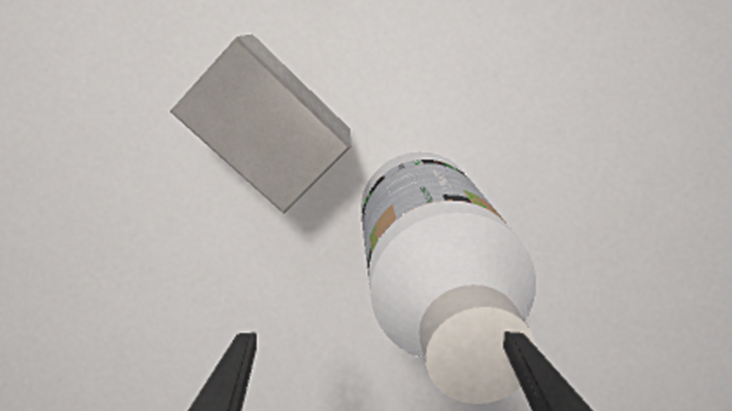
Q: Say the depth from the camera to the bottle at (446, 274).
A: Around 16.8 cm
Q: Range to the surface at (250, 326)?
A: Around 29.1 cm
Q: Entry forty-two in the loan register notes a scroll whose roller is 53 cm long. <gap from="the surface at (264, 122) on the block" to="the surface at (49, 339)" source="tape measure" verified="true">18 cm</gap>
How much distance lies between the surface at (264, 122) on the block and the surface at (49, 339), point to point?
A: 18 cm
